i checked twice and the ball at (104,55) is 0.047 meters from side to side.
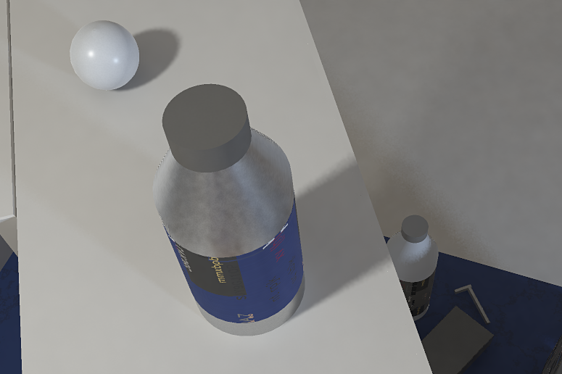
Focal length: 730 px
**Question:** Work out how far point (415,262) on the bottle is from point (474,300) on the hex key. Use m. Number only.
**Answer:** 0.21

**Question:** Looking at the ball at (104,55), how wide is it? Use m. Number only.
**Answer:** 0.047

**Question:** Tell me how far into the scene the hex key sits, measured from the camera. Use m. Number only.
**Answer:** 1.207

